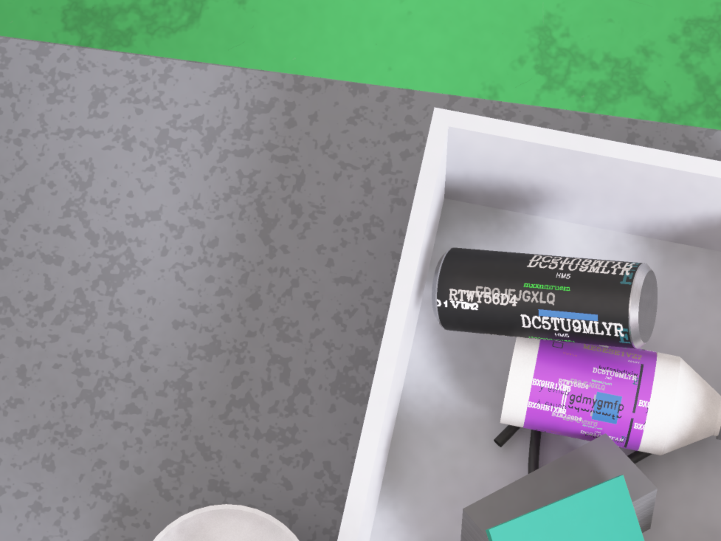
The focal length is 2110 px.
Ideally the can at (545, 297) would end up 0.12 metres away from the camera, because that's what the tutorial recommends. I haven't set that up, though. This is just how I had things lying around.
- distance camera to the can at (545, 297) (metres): 1.3
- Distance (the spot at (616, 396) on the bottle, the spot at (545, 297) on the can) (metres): 0.08
